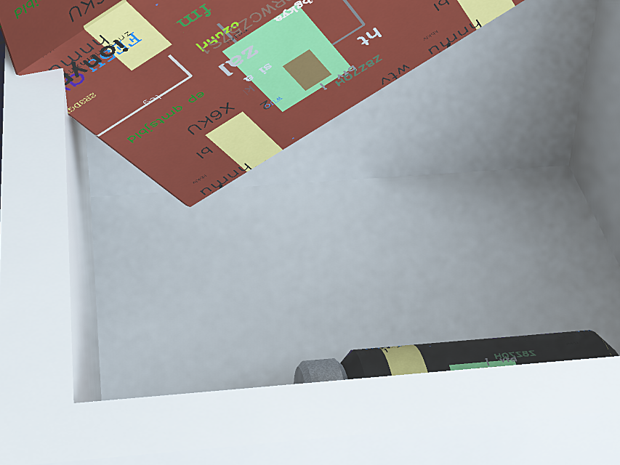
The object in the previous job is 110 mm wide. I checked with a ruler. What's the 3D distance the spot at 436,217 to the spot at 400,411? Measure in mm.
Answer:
Just about 406 mm.
